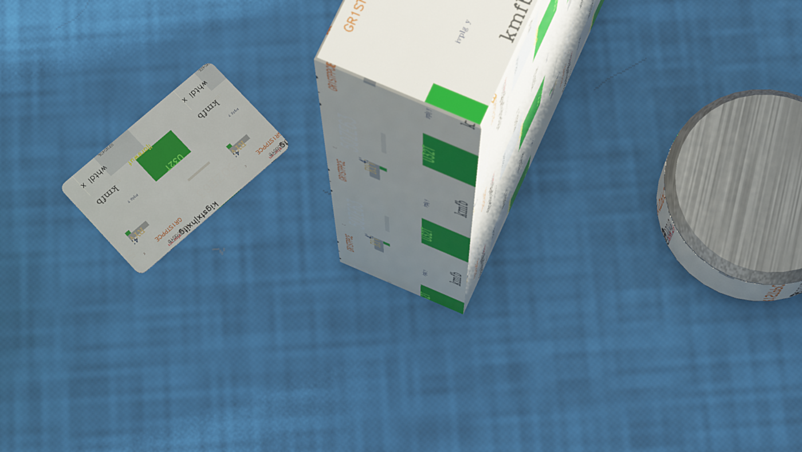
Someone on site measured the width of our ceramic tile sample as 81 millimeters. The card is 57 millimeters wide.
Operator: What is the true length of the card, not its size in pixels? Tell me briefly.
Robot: Along its longest axis, the card measures 91 millimeters.
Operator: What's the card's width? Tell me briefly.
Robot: In reality, the card is 57 millimeters wide.
